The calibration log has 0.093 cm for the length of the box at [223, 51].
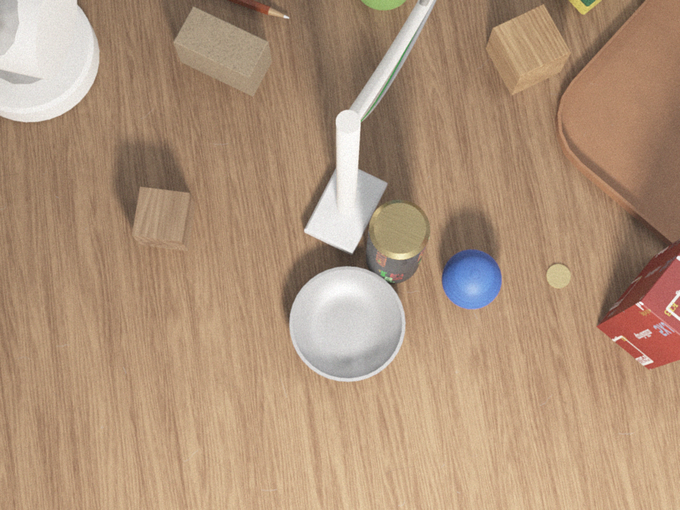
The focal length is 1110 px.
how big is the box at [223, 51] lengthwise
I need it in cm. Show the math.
0.093 cm can't be right, so I'll go by the picture.
Distance from the camera ~ 108.7 cm
Opposite edges: (179, 30), (266, 71)
Size in pixels = sqrt((266 - 179)**2 + (71 - 30)**2) = 96 px
True size = distance from the camera * size in pixels / focal length = 108.7 * 96 / 1110 = 9.4 cm
